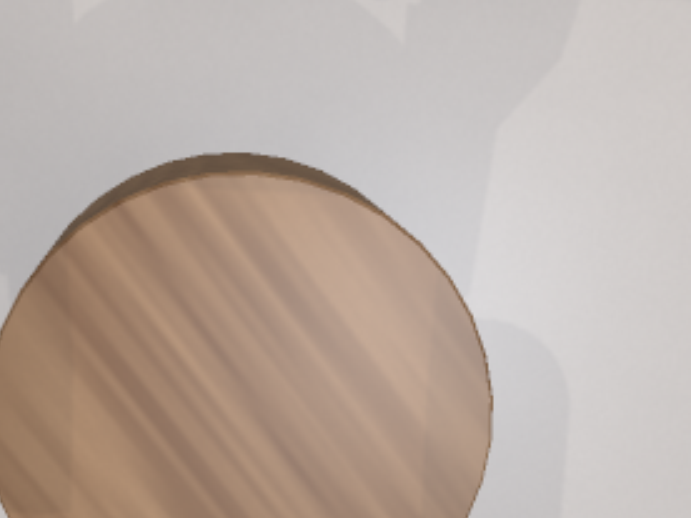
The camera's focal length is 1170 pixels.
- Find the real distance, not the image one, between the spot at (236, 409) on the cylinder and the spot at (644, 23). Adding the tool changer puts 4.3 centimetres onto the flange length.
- 6.6 centimetres.
